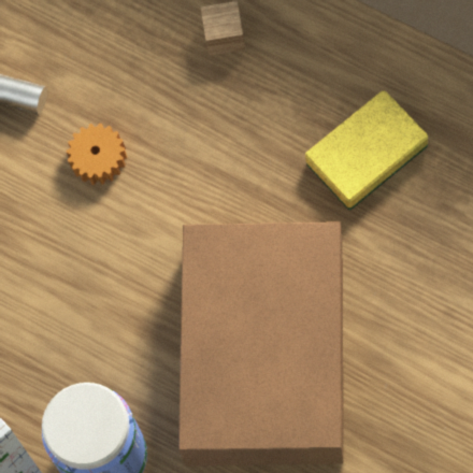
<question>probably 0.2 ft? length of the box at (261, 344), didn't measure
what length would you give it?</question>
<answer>Approximately 0.7 ft</answer>
